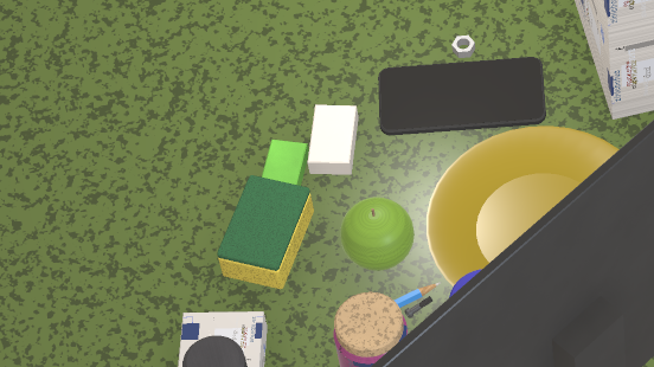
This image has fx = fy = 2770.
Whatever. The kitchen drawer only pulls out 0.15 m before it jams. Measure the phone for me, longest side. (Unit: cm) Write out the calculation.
Distance from the camera ≈ 264.2 cm
Edge pixels: (379, 102), (543, 90)
Apparent size = sqrt((543 - 379)^2 + (102 - 90)^2) = 164 px
True size = distance from the camera * apparent size / focal length = 264.2 * 164 / 2770 = 15.6 cm
